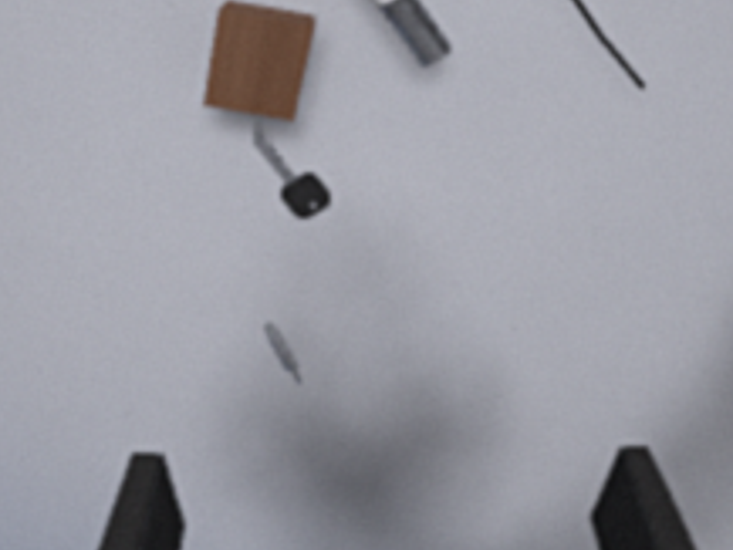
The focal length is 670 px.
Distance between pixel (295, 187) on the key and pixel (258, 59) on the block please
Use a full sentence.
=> The distance from pixel (295, 187) on the key to pixel (258, 59) on the block is 80 millimeters.
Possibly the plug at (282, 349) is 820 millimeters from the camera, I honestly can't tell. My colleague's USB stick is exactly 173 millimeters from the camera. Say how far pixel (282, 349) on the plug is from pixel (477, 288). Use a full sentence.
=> Going straight from pixel (282, 349) on the plug to pixel (477, 288) covers 123 millimeters.
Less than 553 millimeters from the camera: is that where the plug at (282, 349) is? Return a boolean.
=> True
